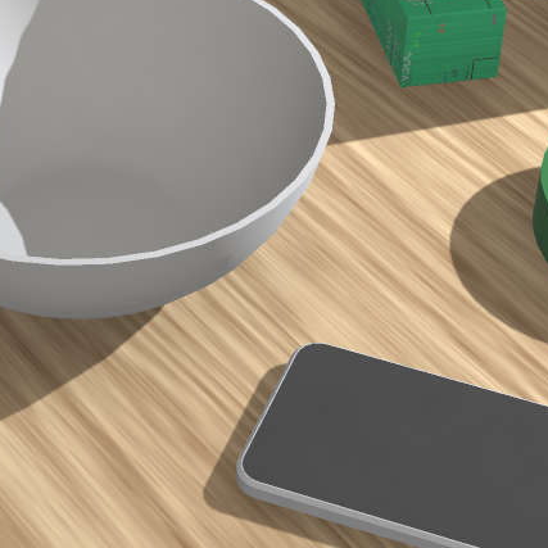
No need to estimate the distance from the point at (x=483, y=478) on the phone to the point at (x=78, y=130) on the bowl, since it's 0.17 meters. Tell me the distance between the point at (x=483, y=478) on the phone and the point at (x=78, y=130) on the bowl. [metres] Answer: I get 0.17 meters.
